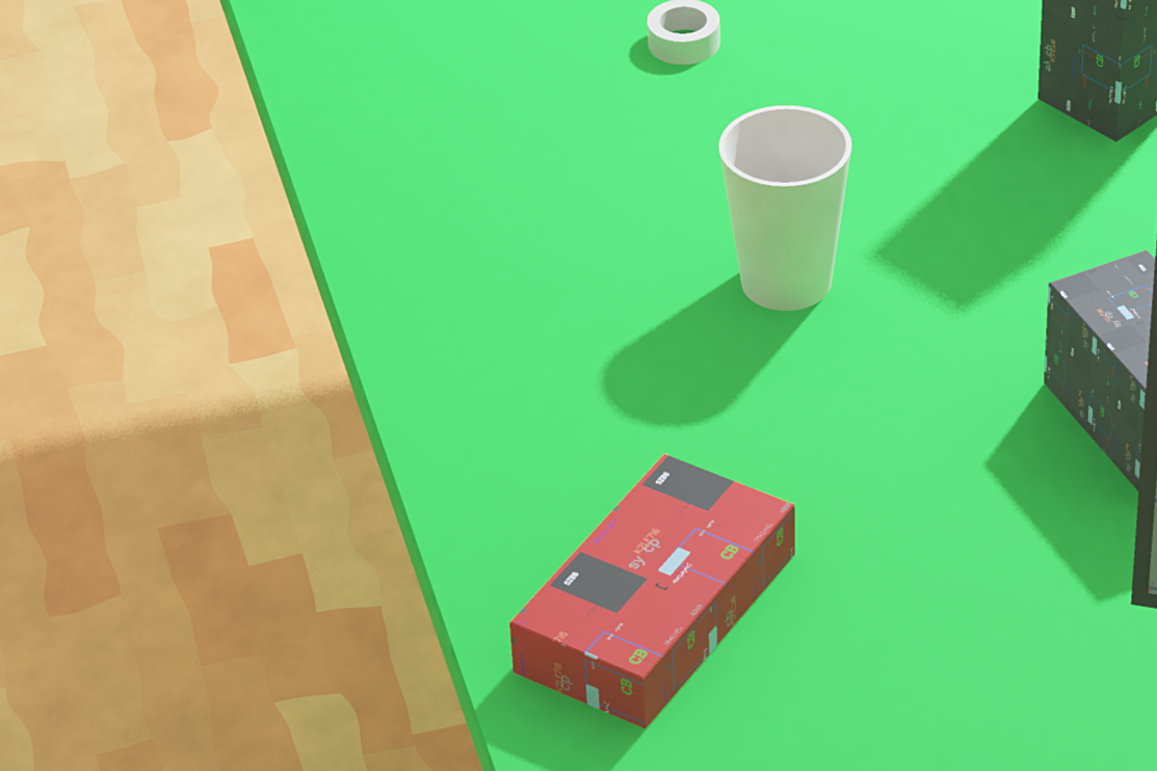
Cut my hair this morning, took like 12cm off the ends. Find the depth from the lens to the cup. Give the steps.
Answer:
Actual size ≈ 12.5 cm
Edge pixels: (785, 106), (785, 310)
Apparent size = 310 − 106 = 204 px
Focal length ≈ 3940 px
Depth = focal length × actual size / apparent size = 3940 × 12.5 / 204 = 241.4 cm
